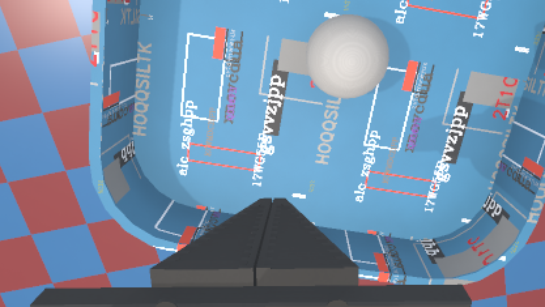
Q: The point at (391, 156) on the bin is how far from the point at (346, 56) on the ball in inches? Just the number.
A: 4.4
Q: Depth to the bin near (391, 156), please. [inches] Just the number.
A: 12.4
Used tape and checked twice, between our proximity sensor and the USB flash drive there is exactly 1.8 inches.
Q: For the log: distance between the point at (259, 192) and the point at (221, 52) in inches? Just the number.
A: 4.6
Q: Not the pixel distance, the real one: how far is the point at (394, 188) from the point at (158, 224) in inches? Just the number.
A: 7.4
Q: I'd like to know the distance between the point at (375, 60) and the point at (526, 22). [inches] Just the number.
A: 5.3
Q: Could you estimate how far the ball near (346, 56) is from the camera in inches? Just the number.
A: 9.3
